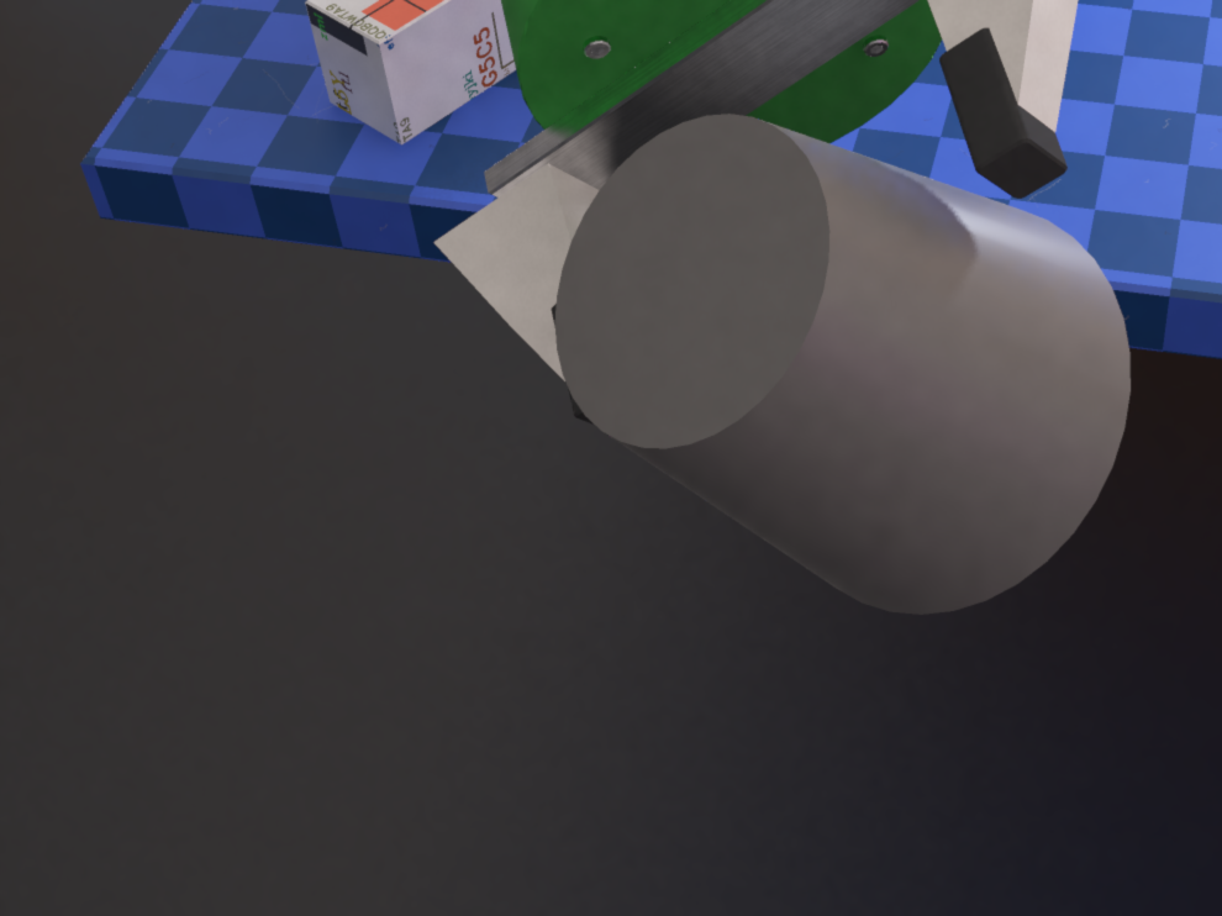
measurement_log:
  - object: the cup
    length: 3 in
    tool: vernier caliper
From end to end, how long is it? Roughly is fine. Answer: 3 in
